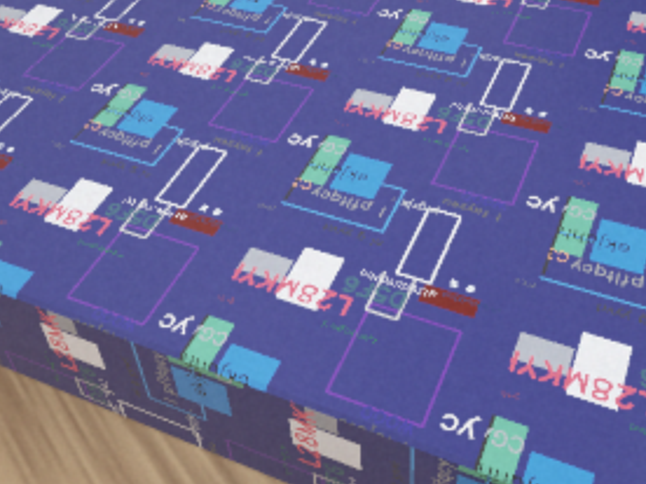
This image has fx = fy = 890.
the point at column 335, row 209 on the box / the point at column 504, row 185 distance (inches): 1.3
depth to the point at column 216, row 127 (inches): 7.5
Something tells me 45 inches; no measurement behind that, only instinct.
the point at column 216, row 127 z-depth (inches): 7.5
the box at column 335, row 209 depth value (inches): 6.7
